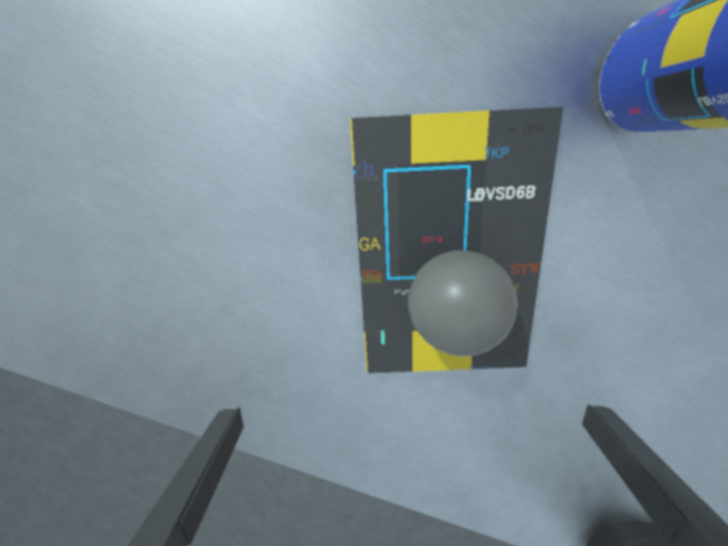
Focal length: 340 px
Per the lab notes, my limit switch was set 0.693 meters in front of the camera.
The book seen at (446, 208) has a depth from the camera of 0.227 meters.
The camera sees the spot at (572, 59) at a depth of 0.207 meters.
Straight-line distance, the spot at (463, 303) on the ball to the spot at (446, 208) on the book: 0.075 meters.
